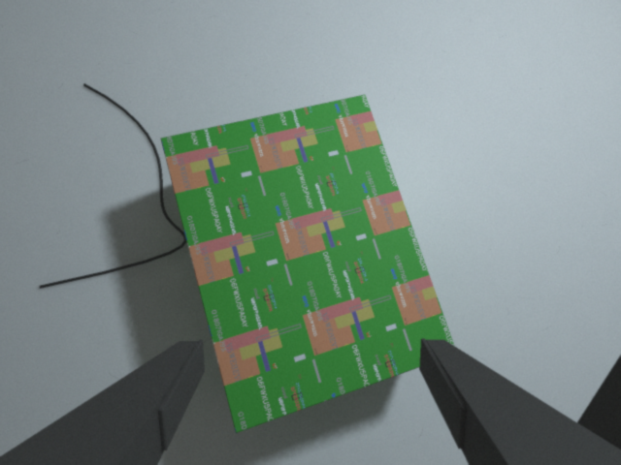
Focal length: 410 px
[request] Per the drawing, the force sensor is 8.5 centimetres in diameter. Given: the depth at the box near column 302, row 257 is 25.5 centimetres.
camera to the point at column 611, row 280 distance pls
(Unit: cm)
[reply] about 37 centimetres
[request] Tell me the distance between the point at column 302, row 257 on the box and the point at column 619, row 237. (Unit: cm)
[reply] about 32 centimetres
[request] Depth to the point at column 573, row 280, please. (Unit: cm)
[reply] about 36.5 centimetres
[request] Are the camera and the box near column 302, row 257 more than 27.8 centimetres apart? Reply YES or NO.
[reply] NO
